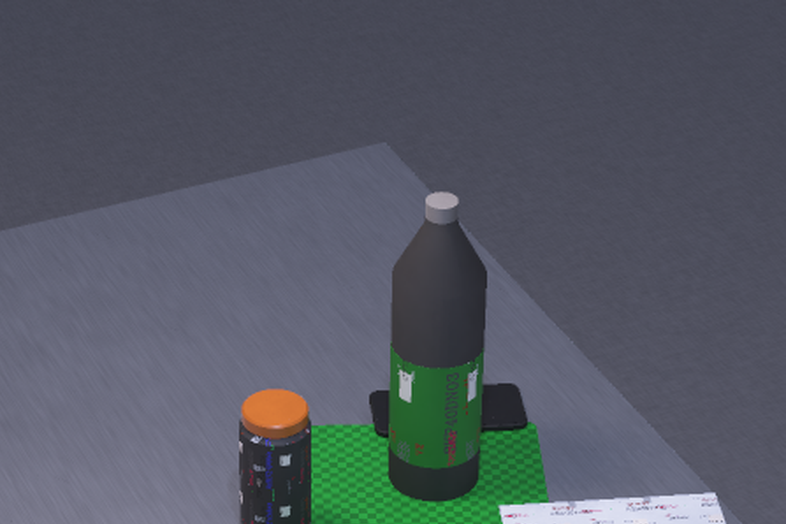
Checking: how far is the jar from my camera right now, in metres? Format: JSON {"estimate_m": 2.8}
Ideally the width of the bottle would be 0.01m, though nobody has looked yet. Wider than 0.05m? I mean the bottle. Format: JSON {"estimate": true}
